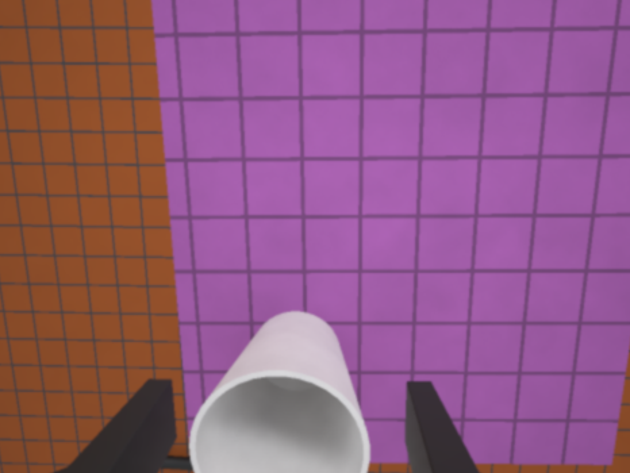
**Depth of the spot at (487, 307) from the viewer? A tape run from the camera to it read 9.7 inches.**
9.7 inches

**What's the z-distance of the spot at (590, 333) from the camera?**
9.7 inches

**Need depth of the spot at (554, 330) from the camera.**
9.8 inches

